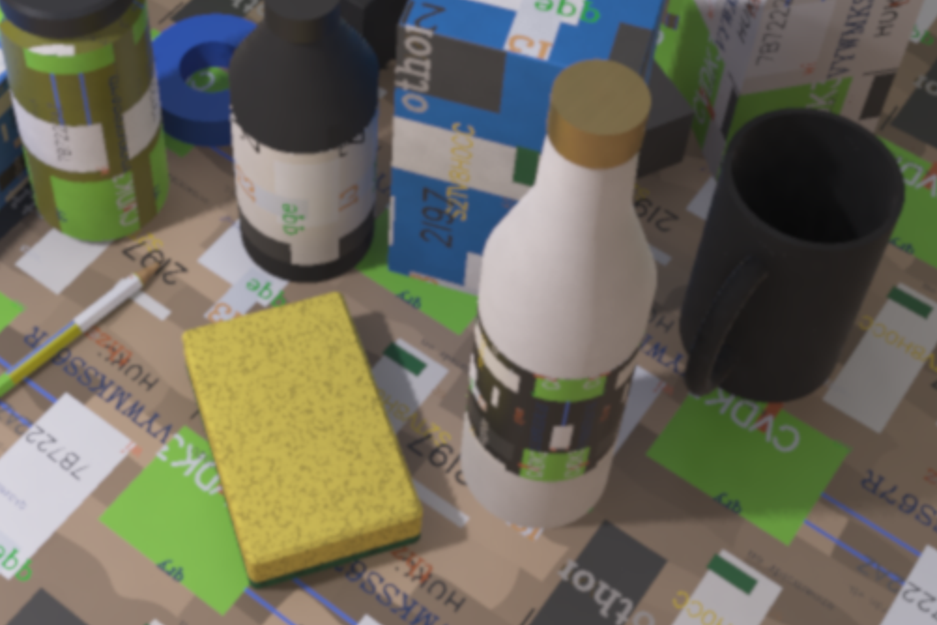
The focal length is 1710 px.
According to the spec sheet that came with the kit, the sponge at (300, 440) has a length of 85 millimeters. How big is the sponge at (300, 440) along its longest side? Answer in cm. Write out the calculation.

True size = 8.5 cm (from the question)
No estimate is needed, so the answer is 8.5 cm.
